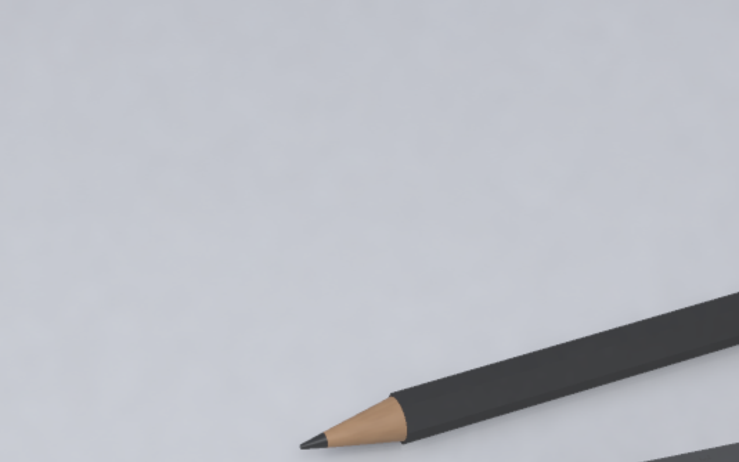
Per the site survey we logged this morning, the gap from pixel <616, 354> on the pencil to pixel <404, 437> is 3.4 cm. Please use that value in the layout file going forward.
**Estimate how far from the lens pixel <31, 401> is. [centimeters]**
42.2 cm

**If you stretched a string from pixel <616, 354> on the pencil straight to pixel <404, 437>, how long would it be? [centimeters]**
3.4 cm

